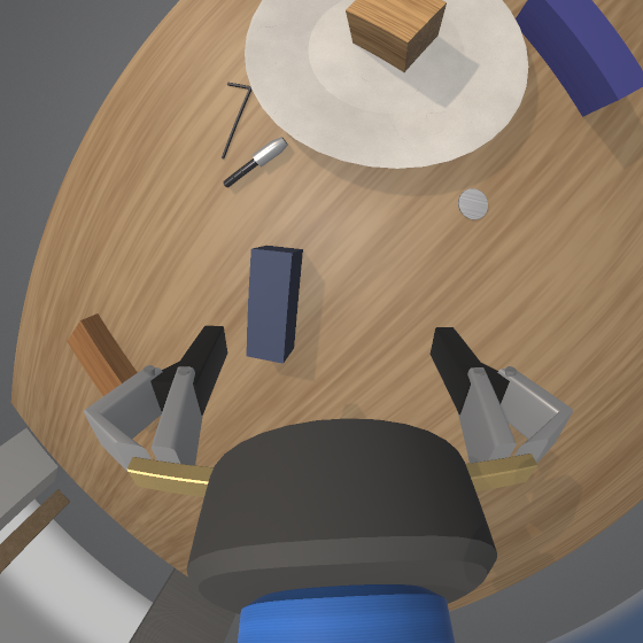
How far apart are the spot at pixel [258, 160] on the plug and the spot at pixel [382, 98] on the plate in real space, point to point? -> around 9.6 centimetres
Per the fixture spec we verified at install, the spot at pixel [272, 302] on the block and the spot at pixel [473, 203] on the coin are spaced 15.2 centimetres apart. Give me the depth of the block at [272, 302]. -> around 21.6 centimetres
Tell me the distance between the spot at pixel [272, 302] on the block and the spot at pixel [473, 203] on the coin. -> 15.2 centimetres
